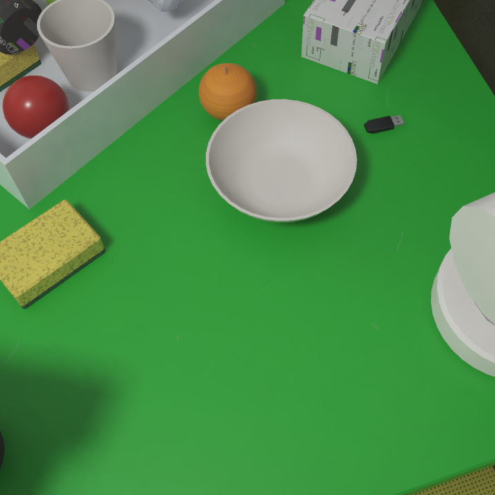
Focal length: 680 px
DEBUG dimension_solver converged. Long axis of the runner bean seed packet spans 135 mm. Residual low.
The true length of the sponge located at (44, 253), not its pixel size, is 92 mm.
